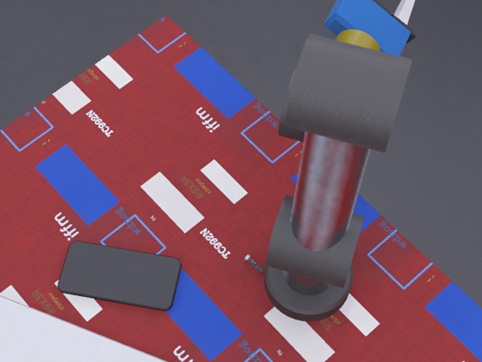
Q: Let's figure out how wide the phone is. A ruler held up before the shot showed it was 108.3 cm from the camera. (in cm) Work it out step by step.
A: Distance from the camera ≈ 108.3 cm (as stated)
Opposite edges: (114, 302), (124, 249)
Size in pixels = √((124 - 114)² + (302 - 249)²) = 54 px
Focal length ≈ 800 px
Physical size = distance from the camera × size in pixels / focal length = 108.3 × 54 / 800 = 7.3 cm
